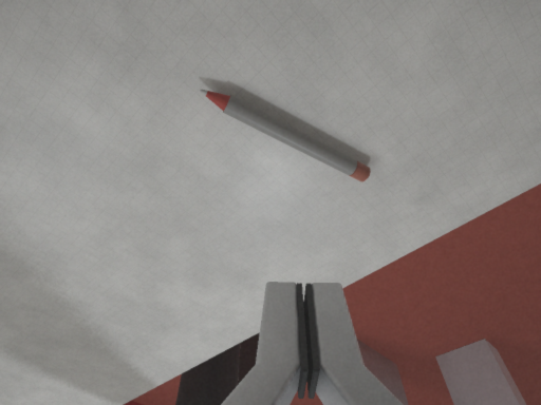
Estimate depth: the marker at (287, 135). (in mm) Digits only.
203

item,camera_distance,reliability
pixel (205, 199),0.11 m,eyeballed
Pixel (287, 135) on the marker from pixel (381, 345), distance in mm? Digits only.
2276

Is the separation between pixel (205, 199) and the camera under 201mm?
No

